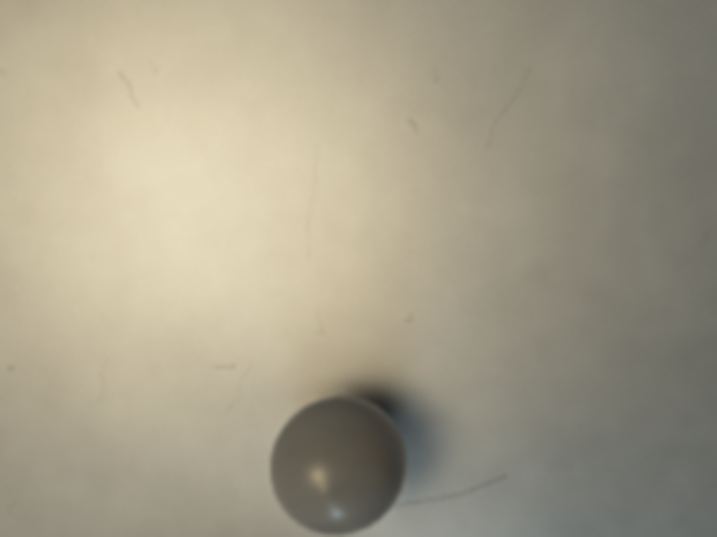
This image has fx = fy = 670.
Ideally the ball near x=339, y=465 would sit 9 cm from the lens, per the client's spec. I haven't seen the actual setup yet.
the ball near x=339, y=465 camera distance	19 cm
